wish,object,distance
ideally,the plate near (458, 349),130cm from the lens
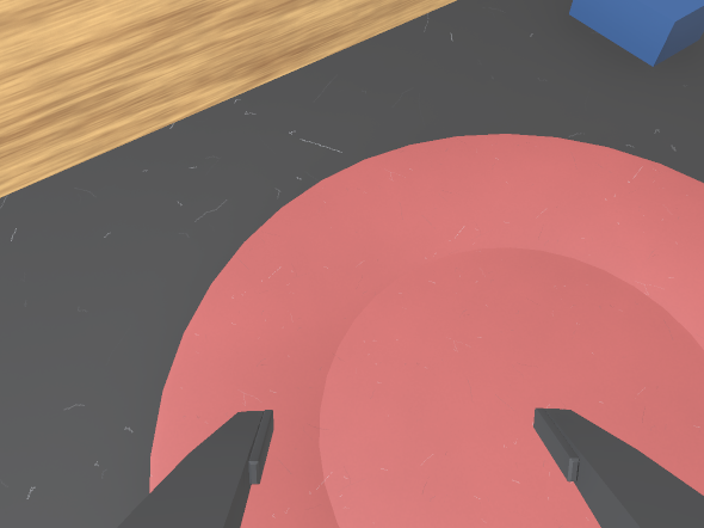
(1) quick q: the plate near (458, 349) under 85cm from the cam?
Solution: yes
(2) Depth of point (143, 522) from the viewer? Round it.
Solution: 8cm or so.
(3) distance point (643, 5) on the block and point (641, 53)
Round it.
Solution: The distance is about 2cm.
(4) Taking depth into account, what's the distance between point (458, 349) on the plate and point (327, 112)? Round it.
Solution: About 13cm, straight-line.
